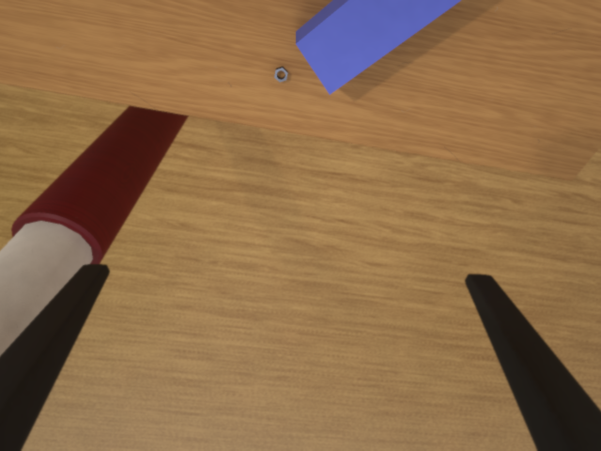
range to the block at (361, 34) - 217 mm
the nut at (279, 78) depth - 267 mm
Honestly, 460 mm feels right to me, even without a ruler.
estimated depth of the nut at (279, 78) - 267 mm
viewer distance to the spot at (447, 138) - 306 mm
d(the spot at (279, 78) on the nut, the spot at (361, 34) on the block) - 75 mm
